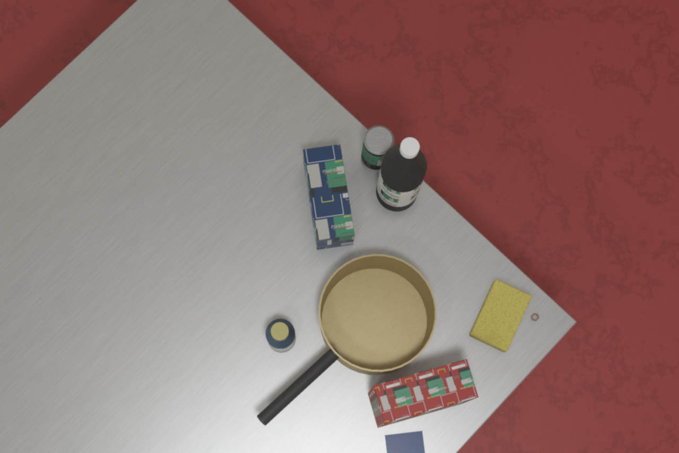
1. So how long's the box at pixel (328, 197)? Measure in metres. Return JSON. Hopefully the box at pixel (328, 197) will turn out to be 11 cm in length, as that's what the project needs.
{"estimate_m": 0.18}
